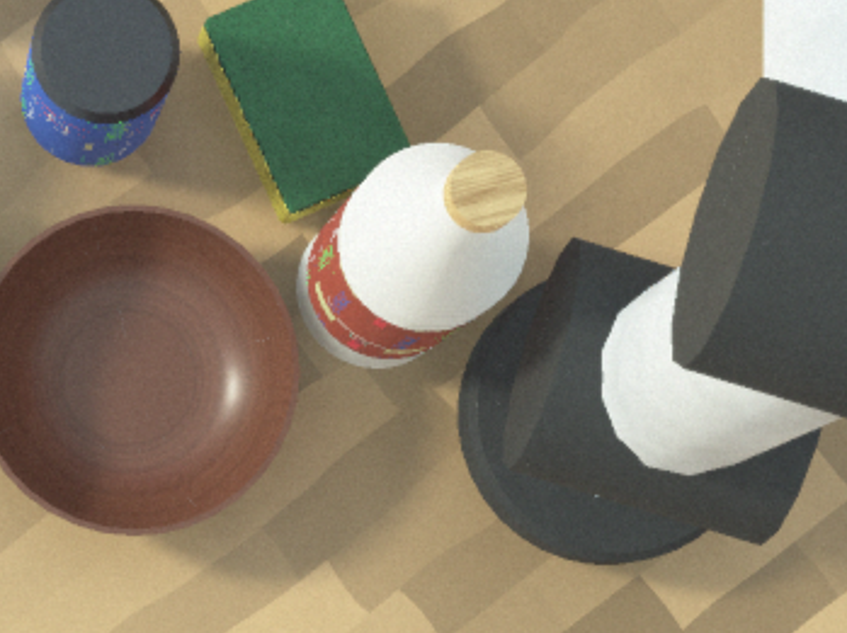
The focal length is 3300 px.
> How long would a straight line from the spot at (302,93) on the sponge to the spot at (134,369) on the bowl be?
Around 0.15m.
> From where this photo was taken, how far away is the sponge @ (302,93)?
Around 1.54m.
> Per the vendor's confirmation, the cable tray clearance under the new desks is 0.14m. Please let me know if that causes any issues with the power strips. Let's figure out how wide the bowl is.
Around 0.15m.
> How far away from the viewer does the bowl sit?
Around 1.55m.
